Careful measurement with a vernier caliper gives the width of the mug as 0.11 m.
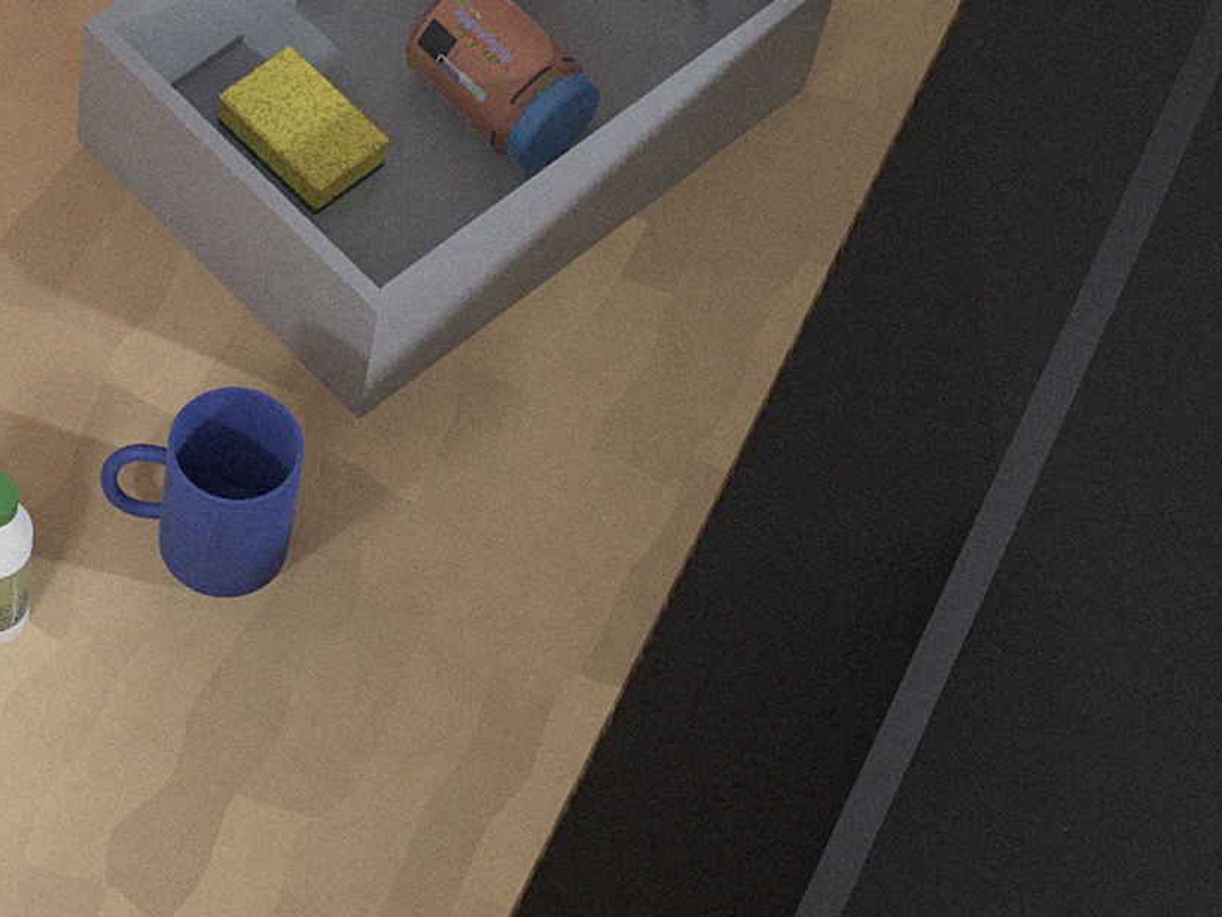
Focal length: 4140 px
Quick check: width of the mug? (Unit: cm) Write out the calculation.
Actual span ≈ 11.0 cm (given)
Answer: 11.0 cm
